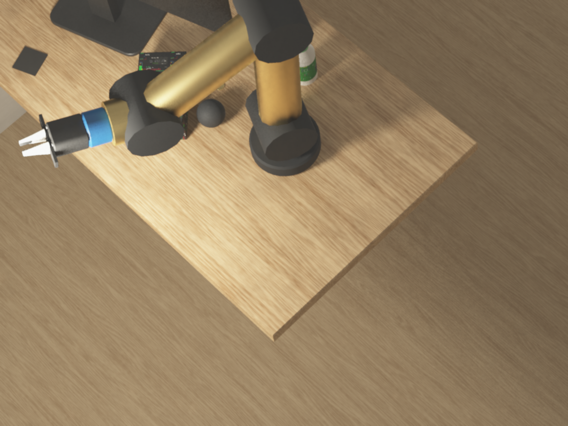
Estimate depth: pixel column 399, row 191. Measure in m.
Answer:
approximately 2.79 m
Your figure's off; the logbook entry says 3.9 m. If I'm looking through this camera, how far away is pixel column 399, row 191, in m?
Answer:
3.9 m
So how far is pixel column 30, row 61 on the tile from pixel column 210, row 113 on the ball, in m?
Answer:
approximately 0.59 m
